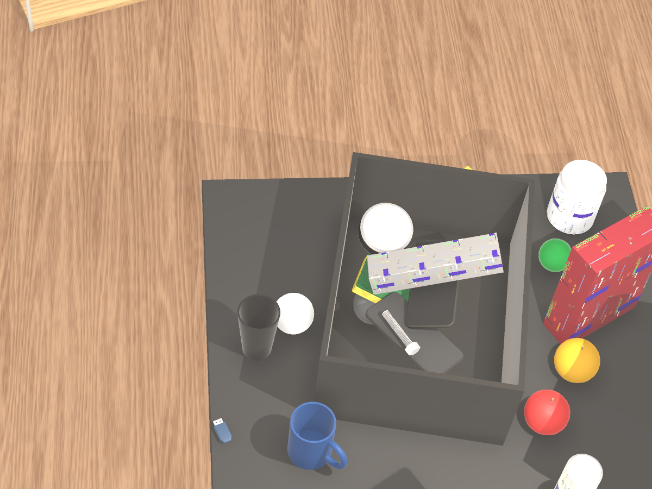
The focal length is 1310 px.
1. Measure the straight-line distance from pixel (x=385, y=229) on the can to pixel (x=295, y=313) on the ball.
Around 0.2 m.
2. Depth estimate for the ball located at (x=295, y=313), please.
Around 2.07 m.
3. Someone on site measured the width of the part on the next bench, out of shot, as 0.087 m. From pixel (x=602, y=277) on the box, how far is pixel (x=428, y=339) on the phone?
Around 0.28 m.
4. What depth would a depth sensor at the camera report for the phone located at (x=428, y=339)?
Around 2.01 m.
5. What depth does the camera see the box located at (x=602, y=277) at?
Around 1.99 m.
